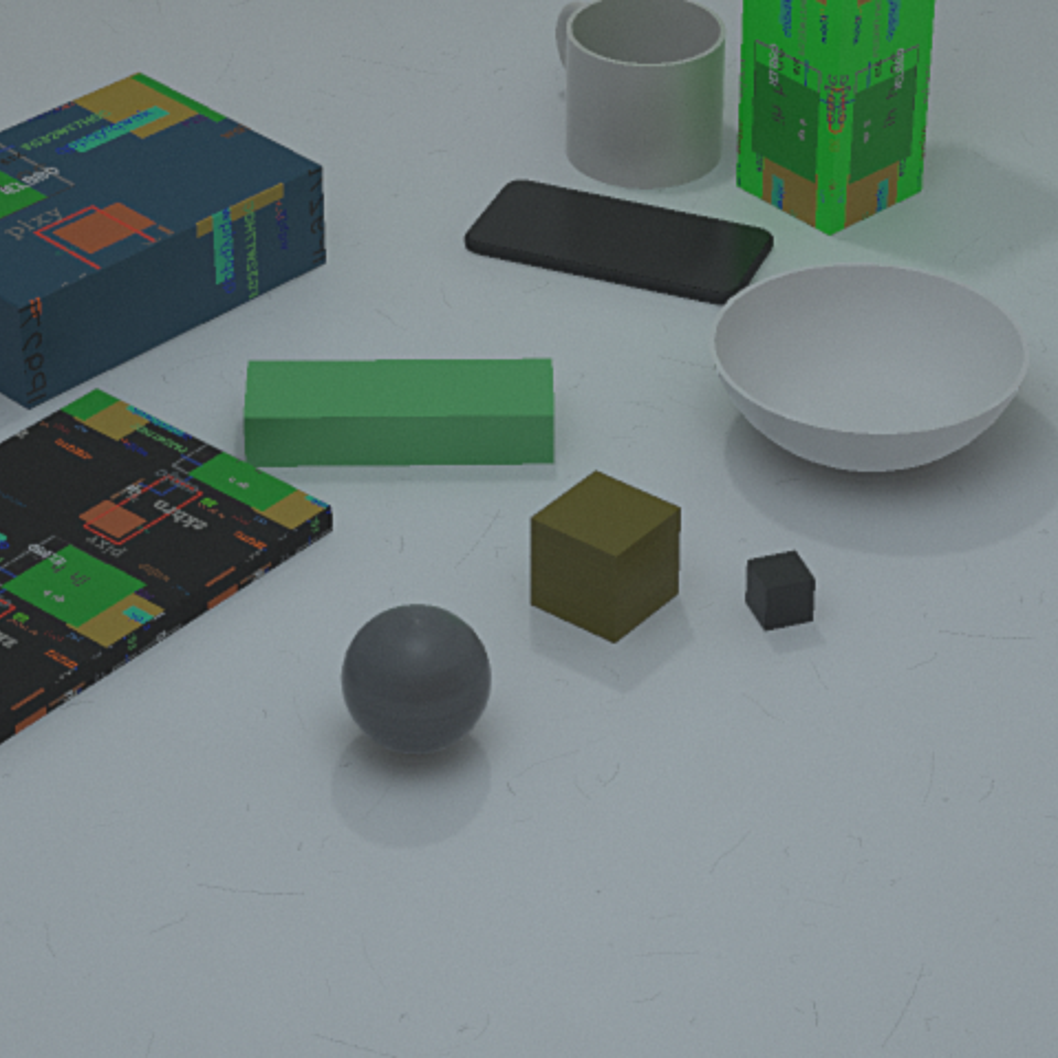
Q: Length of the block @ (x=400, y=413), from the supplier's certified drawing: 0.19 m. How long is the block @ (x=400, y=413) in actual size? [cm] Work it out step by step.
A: Physical size = 19.0 cm (as stated)
No estimate is needed, so the answer is 19.0 cm.
